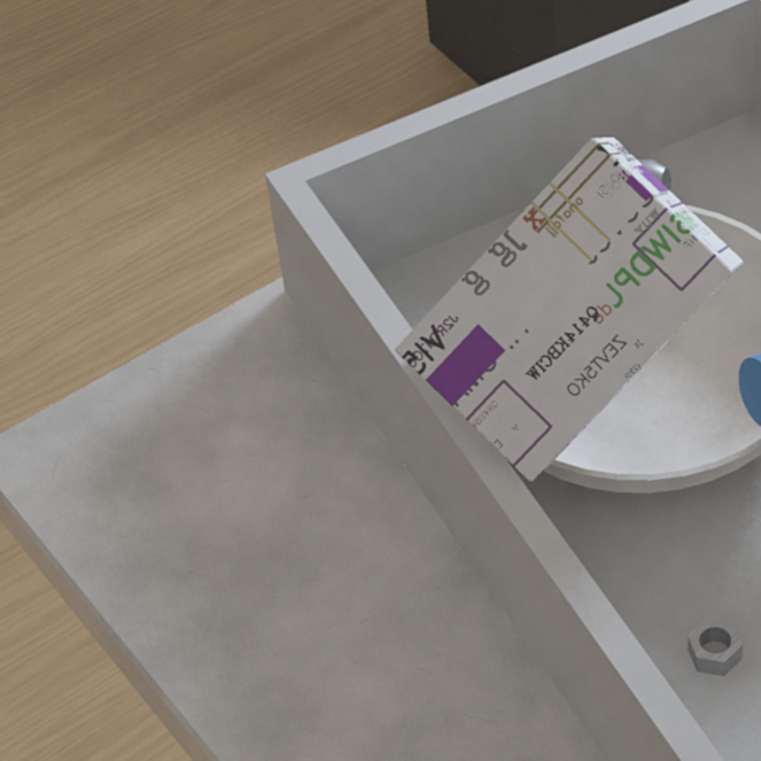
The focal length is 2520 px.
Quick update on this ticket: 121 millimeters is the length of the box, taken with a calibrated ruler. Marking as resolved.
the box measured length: 121 millimeters
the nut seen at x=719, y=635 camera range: 1014 millimeters
